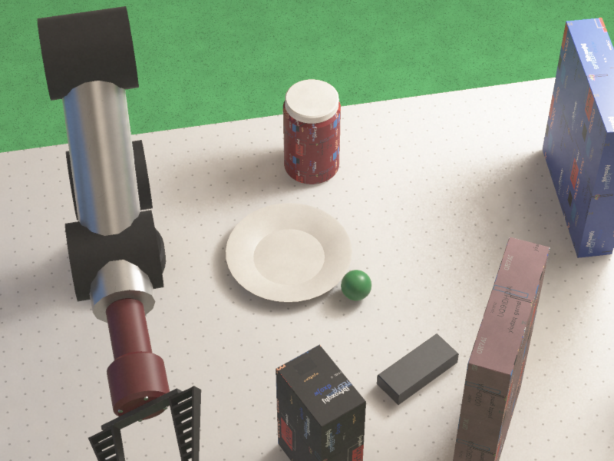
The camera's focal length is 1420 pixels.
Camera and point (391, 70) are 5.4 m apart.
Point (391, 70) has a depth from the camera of 5.4 m.
